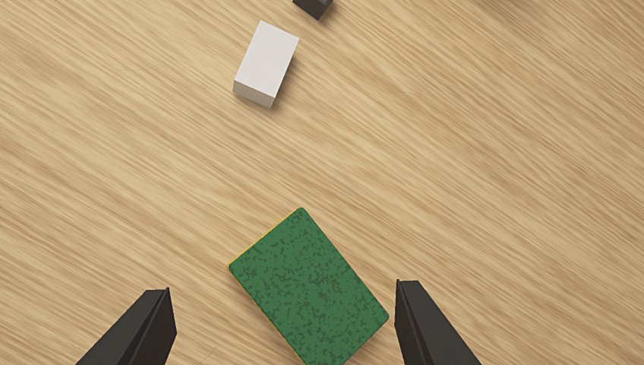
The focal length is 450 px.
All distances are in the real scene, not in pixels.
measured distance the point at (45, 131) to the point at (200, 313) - 17.1 centimetres.
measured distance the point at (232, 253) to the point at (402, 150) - 16.7 centimetres.
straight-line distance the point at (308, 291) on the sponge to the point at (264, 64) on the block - 17.3 centimetres.
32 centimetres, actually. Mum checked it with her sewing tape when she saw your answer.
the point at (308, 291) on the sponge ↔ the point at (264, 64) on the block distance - 32 centimetres.
